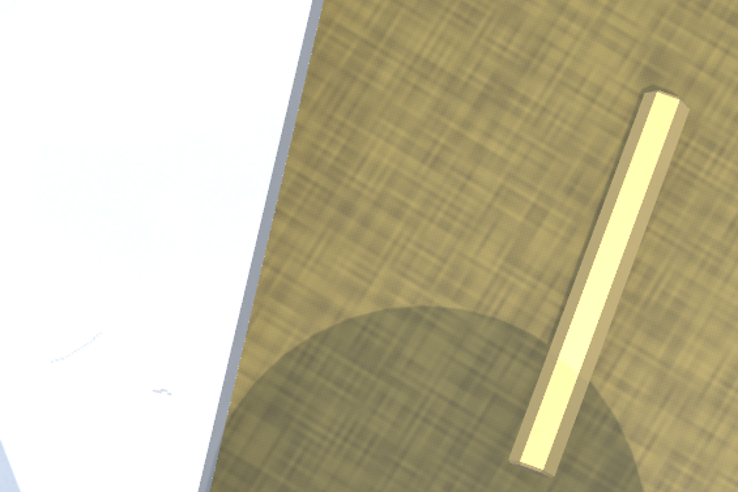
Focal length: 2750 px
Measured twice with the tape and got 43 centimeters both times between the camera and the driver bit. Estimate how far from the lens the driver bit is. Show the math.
Distance from the camera = 43.0 cm, as given
Answer: 43.0 cm
